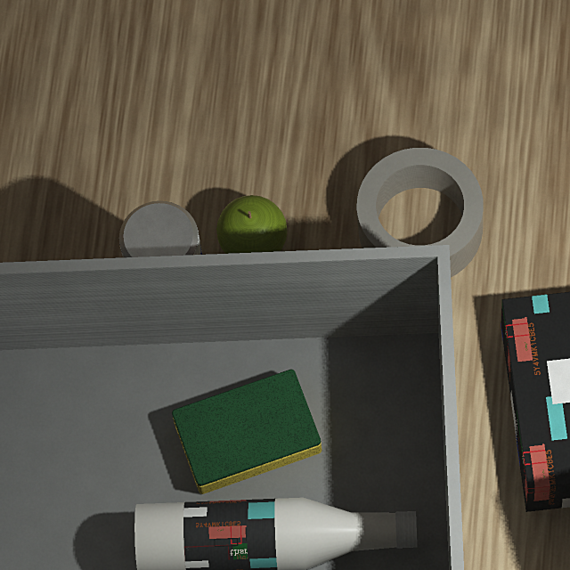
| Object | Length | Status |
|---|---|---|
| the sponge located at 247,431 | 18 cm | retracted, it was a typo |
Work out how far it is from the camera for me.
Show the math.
Physical span: about 11.1 cm
Endpoints: (184, 453), (309, 409)
Span in the image = sqrt((309 - 184)^2 + (453 - 409)^2) = 133 px
Focal length: about 3190 px
Distance = focal length * physical span / span in the image = 3190 * 11.1 / 133 = 266.2 cm
